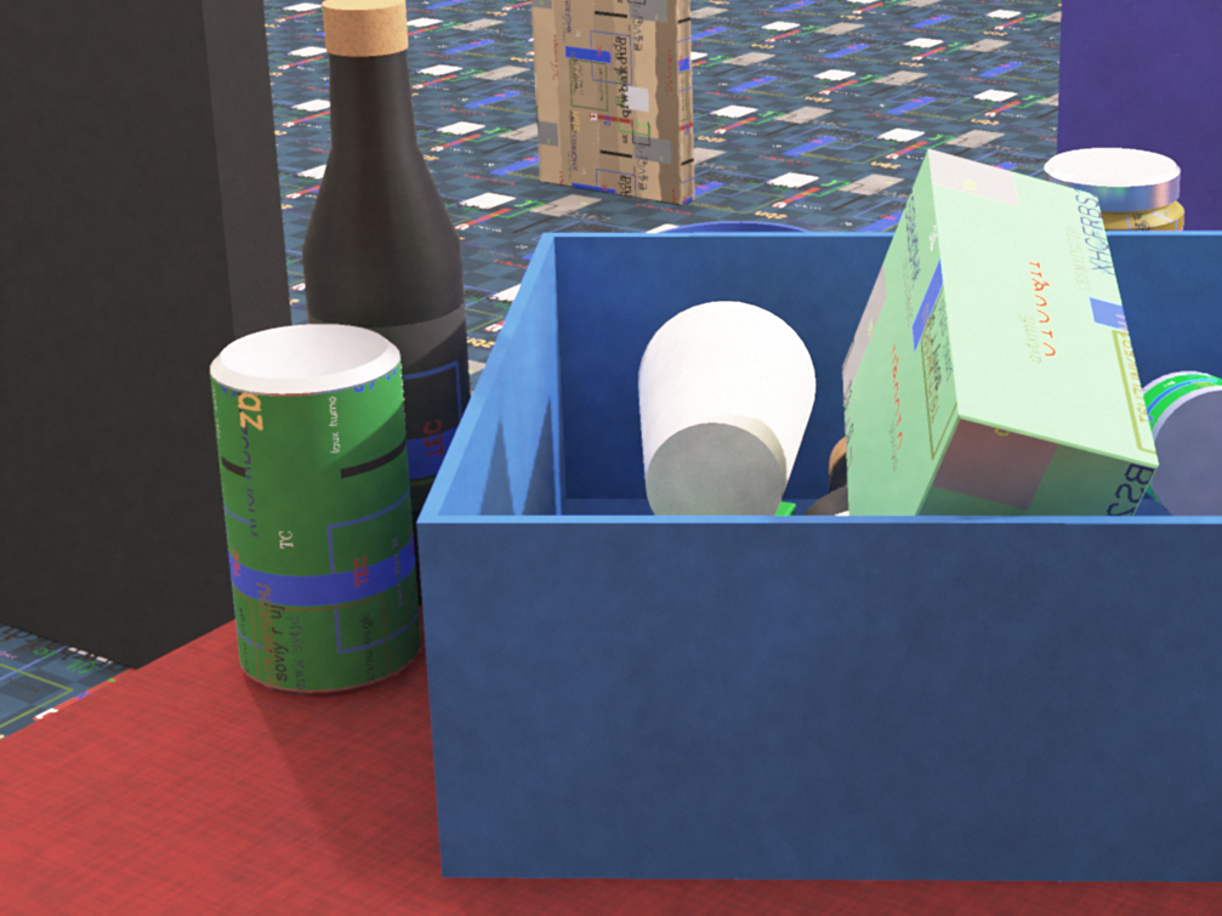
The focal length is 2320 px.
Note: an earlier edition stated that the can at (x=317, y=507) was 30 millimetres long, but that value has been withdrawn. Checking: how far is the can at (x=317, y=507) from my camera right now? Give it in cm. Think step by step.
Real size ≈ 13.3 cm
Opposite edges: (301, 325), (338, 694)
Size in pixels = √((338 - 301)² + (694 - 325)²) = 371 px
Distance from the camera = focal length · real size / size in pixels = 2320 · 13.3 / 371 = 83.2 cm
